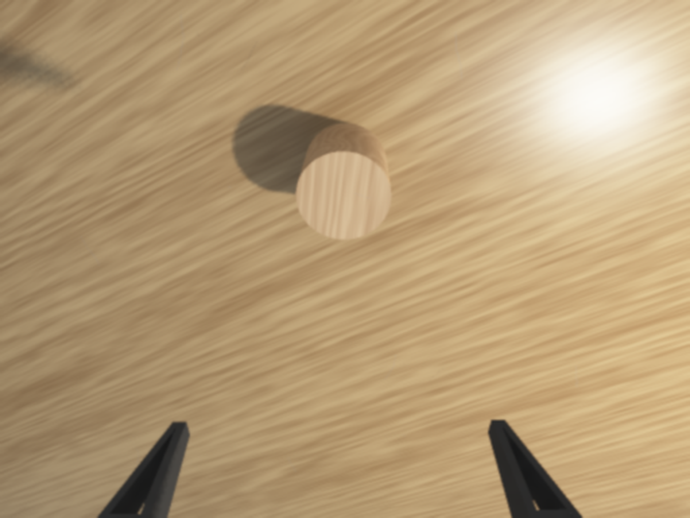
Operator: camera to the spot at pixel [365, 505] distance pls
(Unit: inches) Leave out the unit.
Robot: 18.4
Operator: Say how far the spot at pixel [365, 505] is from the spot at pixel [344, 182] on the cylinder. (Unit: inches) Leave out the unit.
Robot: 14.8
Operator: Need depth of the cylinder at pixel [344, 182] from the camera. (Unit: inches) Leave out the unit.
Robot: 9
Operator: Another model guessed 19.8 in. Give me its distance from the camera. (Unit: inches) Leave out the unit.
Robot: 9
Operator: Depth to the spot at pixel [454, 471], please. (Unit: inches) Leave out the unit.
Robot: 17
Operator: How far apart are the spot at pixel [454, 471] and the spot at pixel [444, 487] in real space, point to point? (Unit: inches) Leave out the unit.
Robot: 1.1
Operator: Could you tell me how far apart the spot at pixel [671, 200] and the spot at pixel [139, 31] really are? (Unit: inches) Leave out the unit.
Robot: 12.7
